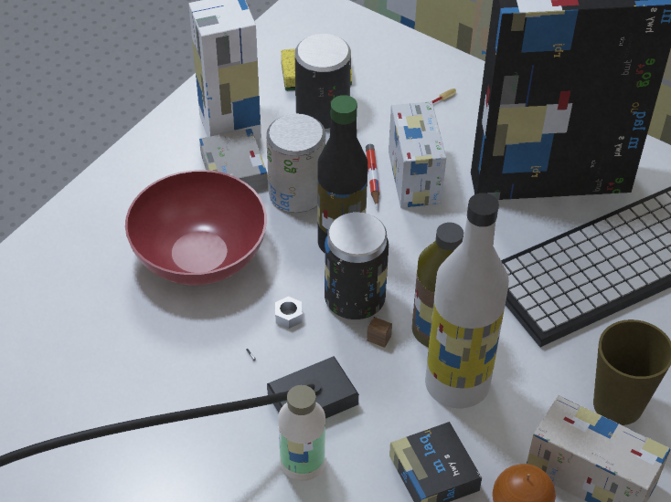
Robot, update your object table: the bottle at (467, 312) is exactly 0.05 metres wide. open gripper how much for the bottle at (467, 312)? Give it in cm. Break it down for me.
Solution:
Actual size: about 5.0 cm, as given
Answer: 5.0 cm
